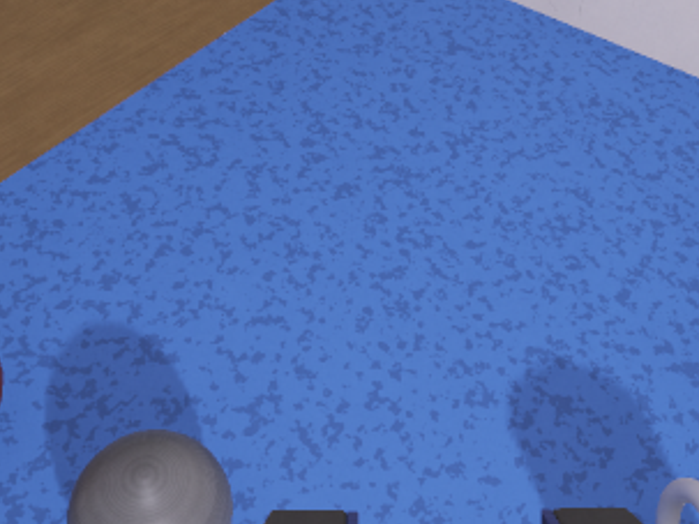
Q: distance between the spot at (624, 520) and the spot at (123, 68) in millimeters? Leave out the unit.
1912
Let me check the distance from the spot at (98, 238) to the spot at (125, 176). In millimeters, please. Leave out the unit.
54
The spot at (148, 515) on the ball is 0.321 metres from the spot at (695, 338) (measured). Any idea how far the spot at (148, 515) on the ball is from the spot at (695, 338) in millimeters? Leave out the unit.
321
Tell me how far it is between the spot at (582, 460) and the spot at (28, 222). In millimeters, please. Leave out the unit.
337
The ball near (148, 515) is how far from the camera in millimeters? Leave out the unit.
319
